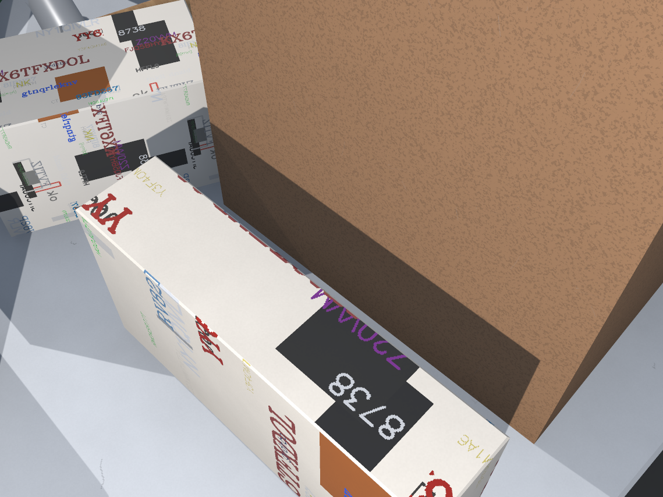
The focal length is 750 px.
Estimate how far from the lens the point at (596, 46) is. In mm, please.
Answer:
185mm.
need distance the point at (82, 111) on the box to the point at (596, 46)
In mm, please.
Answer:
244mm.
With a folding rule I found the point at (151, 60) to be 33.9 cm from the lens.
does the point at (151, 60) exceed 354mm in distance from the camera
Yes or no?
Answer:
No.
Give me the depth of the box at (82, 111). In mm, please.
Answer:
320mm.
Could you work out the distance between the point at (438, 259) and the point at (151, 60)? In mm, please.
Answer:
164mm.
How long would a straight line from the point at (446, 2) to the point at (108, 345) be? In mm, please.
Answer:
213mm.
